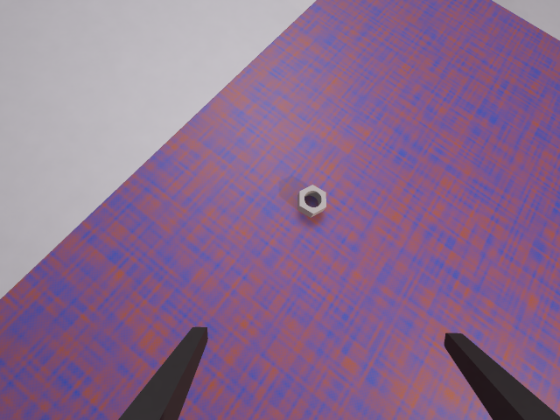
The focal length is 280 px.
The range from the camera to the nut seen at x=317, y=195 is 11 inches.
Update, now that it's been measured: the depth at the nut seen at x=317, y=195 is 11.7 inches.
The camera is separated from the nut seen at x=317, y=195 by 11.7 inches.
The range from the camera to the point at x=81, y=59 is 57.5 inches.
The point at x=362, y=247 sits 11.6 inches from the camera.
